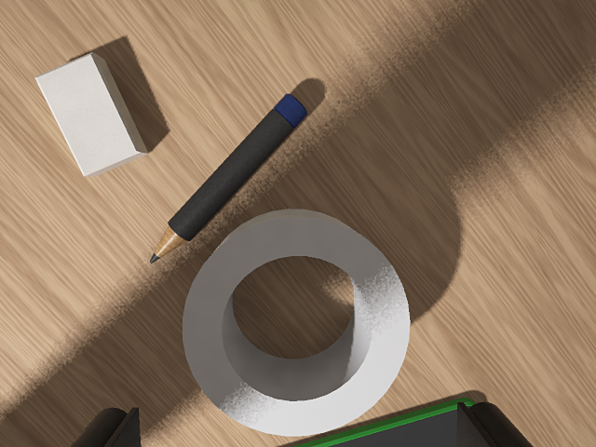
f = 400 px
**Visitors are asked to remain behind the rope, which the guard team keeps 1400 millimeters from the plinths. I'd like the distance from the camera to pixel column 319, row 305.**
Roughly 250 millimeters from the viewpoint.

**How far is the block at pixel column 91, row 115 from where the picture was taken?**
The depth is 214 millimeters.

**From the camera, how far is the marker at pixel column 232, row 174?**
It's roughly 221 millimeters from the lens.

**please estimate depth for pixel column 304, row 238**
About 196 millimeters.

